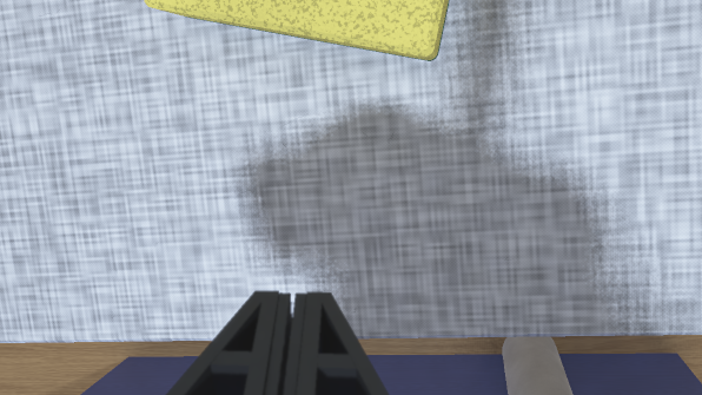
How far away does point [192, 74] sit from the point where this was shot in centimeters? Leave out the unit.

25.8

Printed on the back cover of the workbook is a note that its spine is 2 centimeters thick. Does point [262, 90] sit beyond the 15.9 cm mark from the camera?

yes

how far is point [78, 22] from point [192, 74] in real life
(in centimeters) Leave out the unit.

5.5

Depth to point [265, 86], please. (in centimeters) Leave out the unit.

25.4

